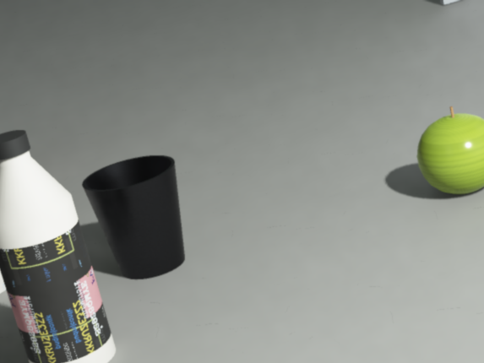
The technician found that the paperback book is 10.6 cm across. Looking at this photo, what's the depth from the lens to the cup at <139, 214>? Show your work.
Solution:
Actual size ≈ 7.2 cm
Edge pixels: (101, 228), (179, 208)
Size in the image = sqrt((179 - 101)^2 + (228 - 208)^2) = 81 px
Focal length ≈ 1260 px
Distance = focal length * actual size / size in the image = 1260 * 7.2 / 81 = 112.0 cm
